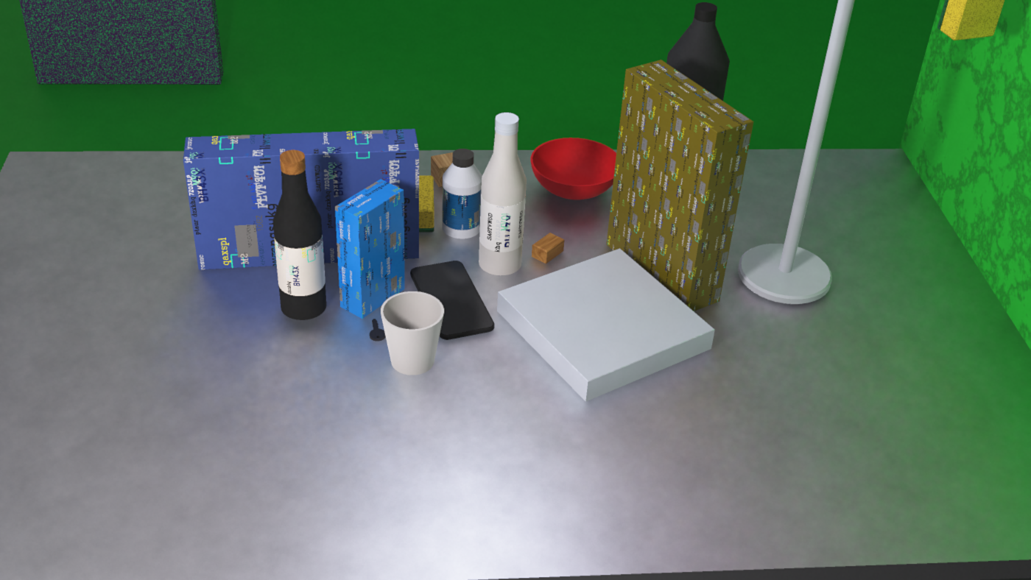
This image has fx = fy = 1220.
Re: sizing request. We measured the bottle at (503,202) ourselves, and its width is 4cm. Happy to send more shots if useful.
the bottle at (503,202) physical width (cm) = 4
